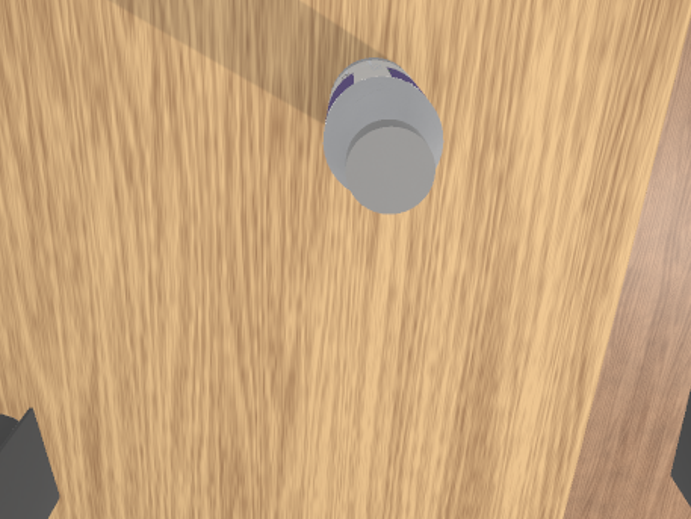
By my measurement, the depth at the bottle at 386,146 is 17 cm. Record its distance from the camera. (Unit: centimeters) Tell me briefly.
The camera is 17 cm from the bottle at 386,146.

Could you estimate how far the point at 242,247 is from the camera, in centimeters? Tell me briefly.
31.5 cm.

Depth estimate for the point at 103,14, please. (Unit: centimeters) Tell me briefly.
27.1 cm from the camera.

